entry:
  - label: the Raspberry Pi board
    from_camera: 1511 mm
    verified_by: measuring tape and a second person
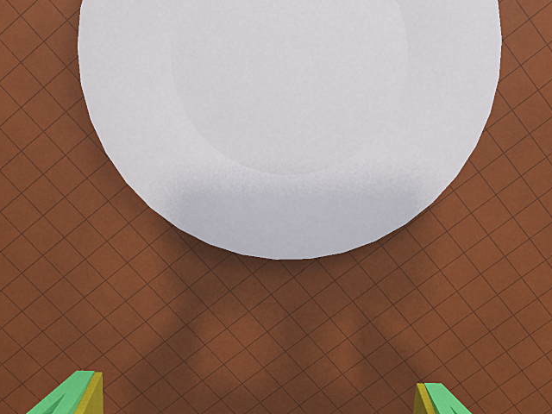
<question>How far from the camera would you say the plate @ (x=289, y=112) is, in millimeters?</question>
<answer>434 mm</answer>
